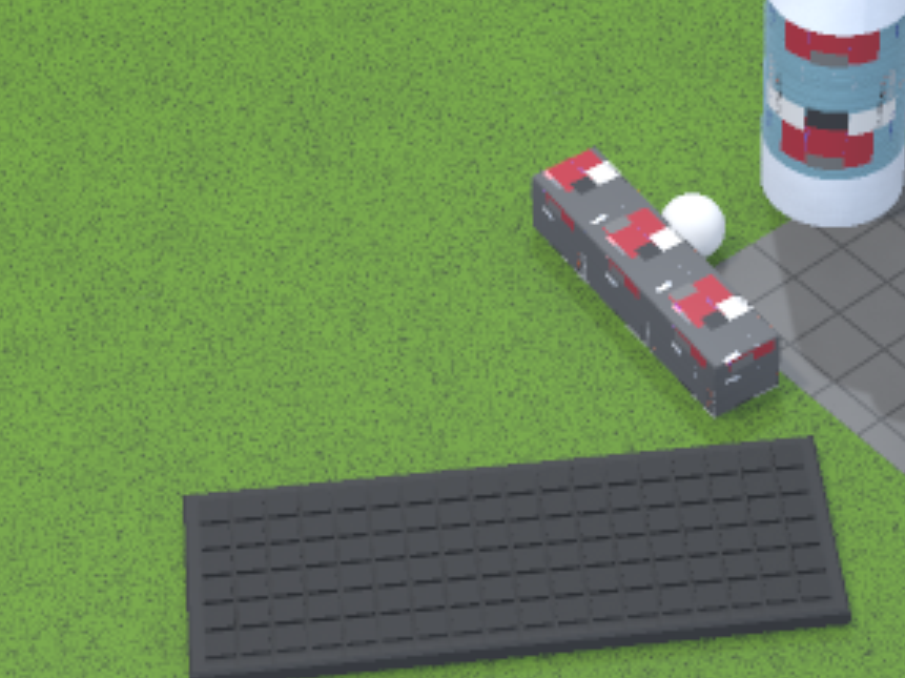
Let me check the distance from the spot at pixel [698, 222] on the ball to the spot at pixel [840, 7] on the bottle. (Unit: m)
0.16 m
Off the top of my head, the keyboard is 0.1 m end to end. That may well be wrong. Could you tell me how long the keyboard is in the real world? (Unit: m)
0.36 m
